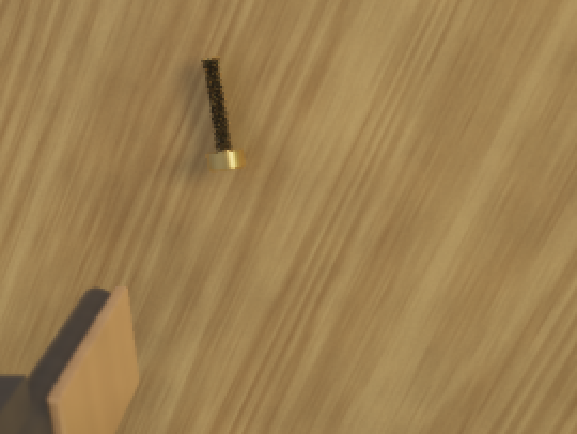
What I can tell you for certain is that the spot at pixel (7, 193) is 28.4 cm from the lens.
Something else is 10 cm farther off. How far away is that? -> 38.4 cm.
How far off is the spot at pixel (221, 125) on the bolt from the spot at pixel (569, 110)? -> Approximately 8.7 cm.
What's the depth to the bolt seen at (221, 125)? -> Approximately 25.2 cm.
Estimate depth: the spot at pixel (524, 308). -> Approximately 23.9 cm.
